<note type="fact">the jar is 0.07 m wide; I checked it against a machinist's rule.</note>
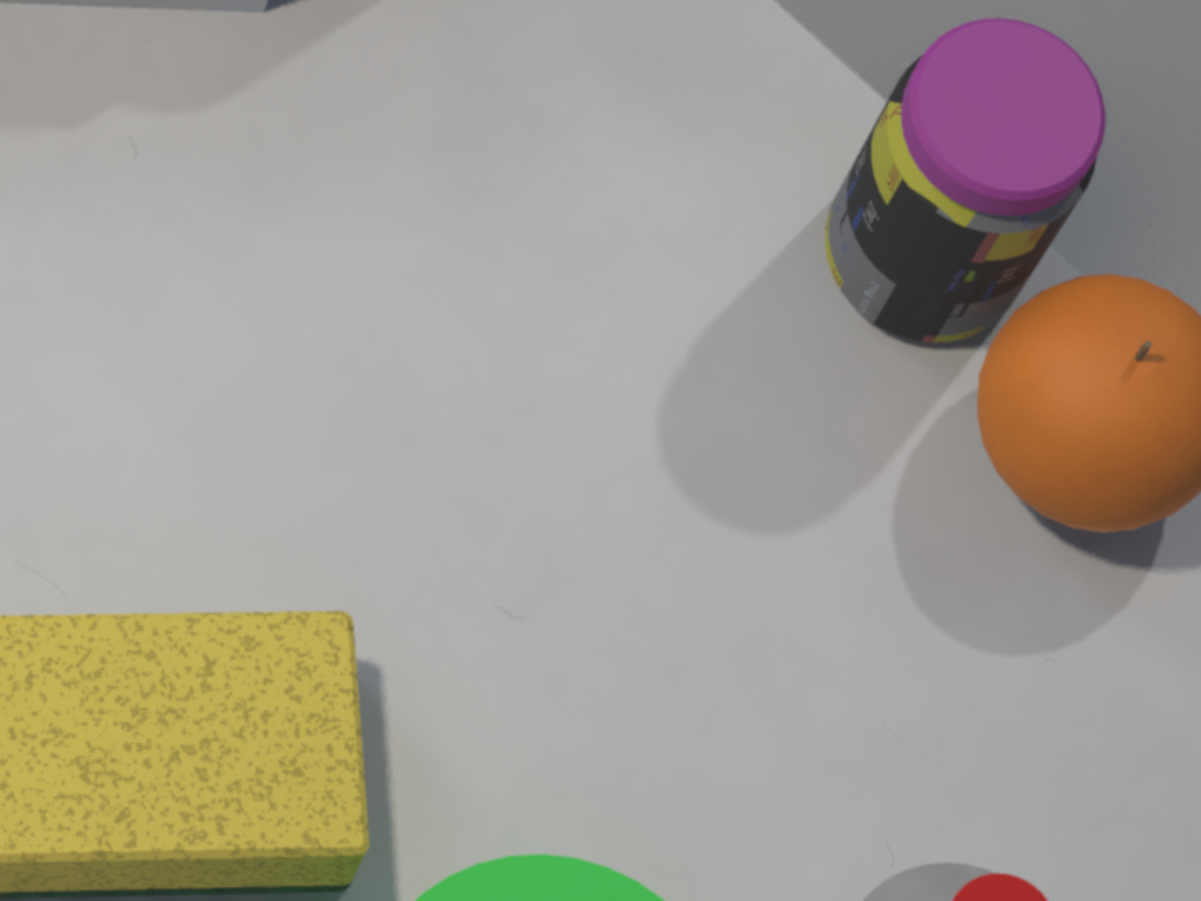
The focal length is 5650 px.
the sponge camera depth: 1.82 m.
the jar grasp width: 0.07 m.
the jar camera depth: 1.84 m.
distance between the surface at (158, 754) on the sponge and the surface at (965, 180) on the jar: 0.32 m.
